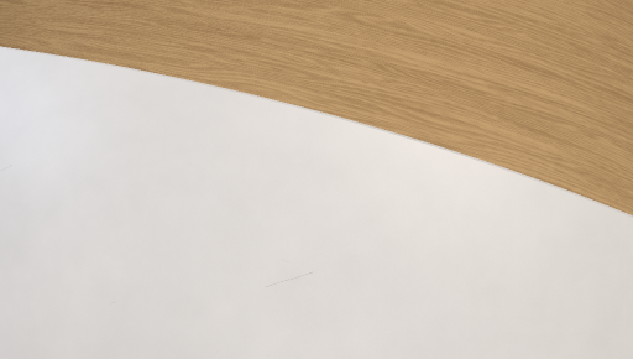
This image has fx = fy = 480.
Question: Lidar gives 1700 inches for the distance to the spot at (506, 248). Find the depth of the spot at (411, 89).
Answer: Looks like 41.9 inches.

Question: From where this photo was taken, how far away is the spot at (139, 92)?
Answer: I'd estimate 11.4 inches.

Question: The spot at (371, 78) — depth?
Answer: 42.6 inches or so.

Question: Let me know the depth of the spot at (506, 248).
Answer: I think there's been a mix-up: it looks like 9.6 inches, not 1700 inches.

